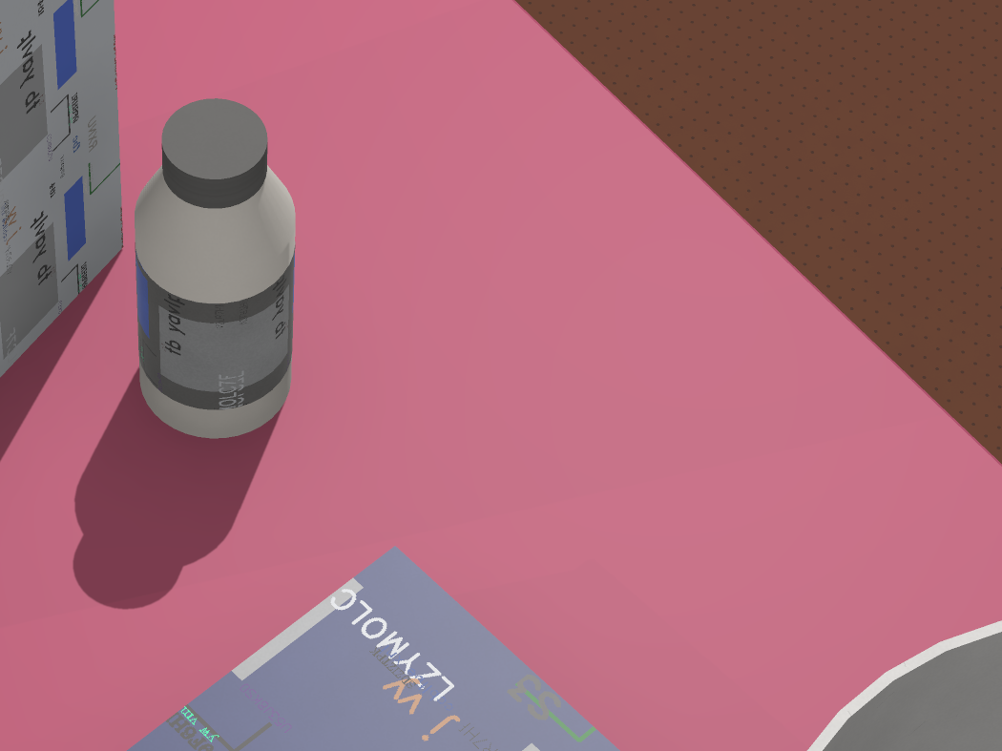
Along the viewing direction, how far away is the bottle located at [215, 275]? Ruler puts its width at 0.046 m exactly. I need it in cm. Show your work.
Real span = 4.6 cm (your figure)
Edges: (135, 268), (294, 268)
Span in the image = 294 − 135 = 159 px
Focal length ≈ 3400 px
Depth = focal length × real span / span in the image = 3400 × 4.6 / 159 = 98.4 cm
